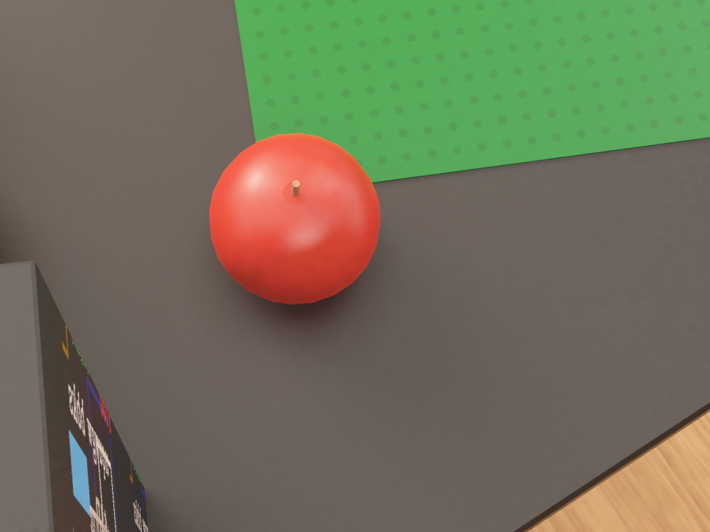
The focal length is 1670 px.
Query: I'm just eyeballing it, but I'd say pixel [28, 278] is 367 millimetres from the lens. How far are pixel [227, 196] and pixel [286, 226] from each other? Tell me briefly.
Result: As the crow flies, pixel [227, 196] to pixel [286, 226] is 26 millimetres.
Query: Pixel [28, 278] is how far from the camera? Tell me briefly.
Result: The distance from the camera to pixel [28, 278] is 327 millimetres.
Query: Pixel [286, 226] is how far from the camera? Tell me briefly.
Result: Pixel [286, 226] has a depth from the camera of 571 millimetres.
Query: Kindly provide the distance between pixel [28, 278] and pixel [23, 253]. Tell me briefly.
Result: The vector from pixel [28, 278] to pixel [23, 253] has a length of 302 millimetres.
